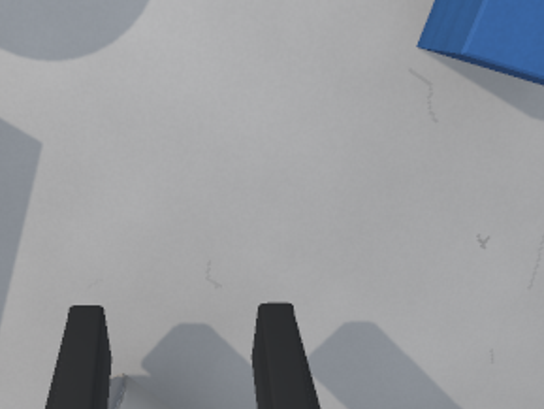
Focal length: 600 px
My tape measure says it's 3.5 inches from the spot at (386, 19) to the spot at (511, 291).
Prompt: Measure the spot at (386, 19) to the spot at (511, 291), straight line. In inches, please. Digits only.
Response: 3.5

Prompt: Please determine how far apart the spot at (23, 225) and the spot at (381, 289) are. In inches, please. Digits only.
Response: 4.1

